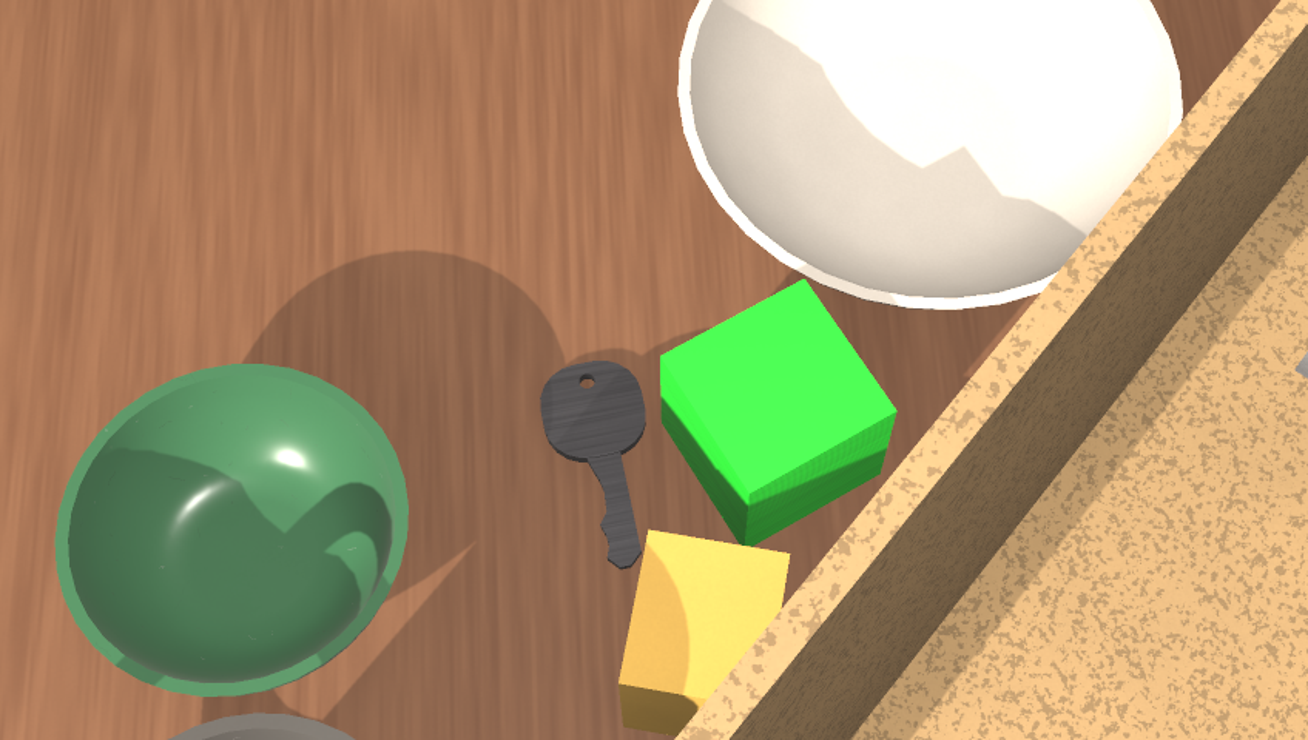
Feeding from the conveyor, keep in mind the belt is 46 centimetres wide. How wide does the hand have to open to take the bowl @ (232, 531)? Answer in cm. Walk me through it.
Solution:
Depth ≈ 43.5 cm
Opposite edges: (56, 530), (406, 530)
Span in the image = 406 − 56 = 350 px
Focal length ≈ 1900 px
True span = depth × span in the image / focal length = 43.5 × 350 / 1900 = 8.0 cm
